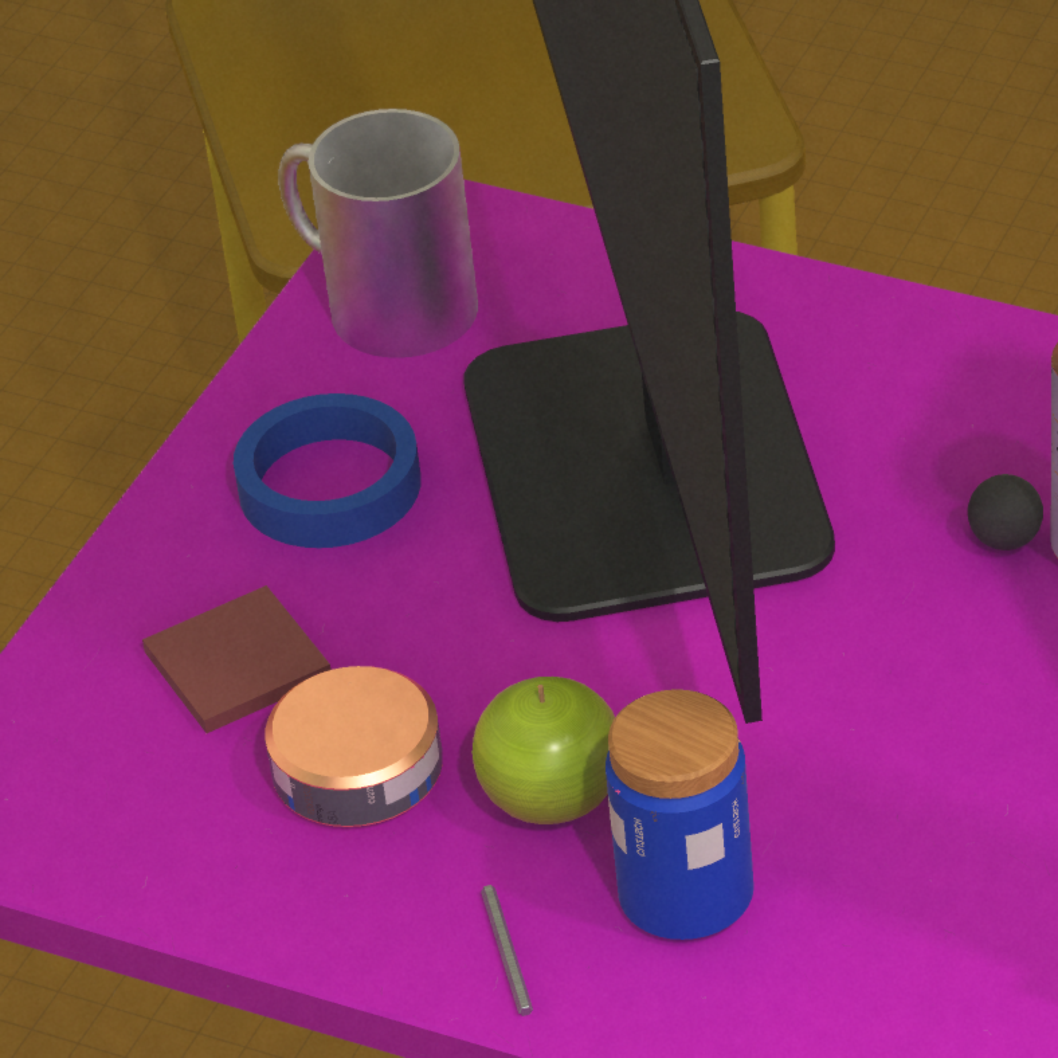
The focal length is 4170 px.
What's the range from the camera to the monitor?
approximately 2.27 m
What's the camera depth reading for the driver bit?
approximately 1.98 m
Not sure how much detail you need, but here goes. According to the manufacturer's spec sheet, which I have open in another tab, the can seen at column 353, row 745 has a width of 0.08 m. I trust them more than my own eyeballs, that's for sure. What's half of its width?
0.04 m
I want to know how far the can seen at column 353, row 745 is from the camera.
approximately 1.96 m
